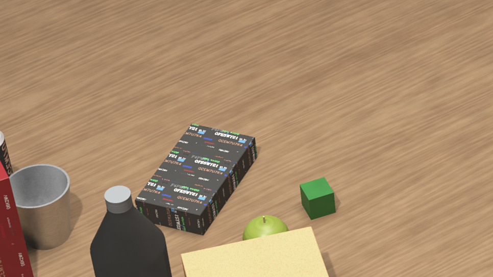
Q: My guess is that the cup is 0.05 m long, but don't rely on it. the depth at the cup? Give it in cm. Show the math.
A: Real size ≈ 11.5 cm
Edge pixels: (35, 164), (56, 246)
Apparent size = sqrt((56 - 35)^2 + (246 - 164)^2) = 85 px
Focal length ≈ 1800 px
Distance = focal length * real size / apparent size = 1800 * 11.5 / 85 = 243.5 cm
